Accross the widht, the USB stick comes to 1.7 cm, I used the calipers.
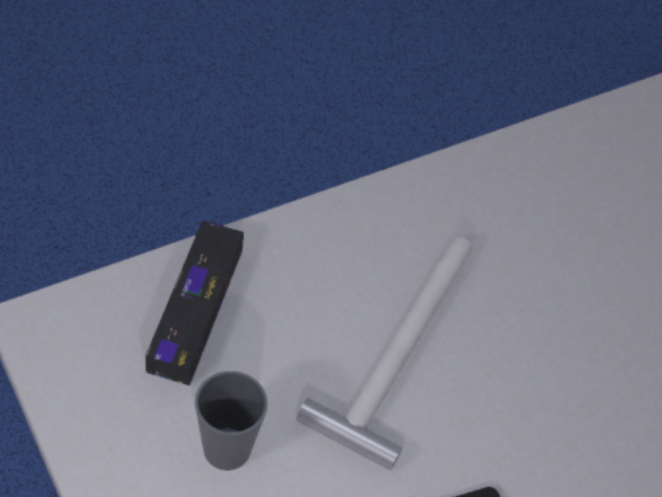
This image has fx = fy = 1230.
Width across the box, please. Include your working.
Depth: about 131.3 cm
Endpoints: (172, 293), (217, 311)
Size in pixels = sqrt((217 - 172)^2 + (311 - 293)^2) = 48 px
Physical size = depth * size in pixels / focal length = 131.3 * 48 / 1230 = 5.1 cm
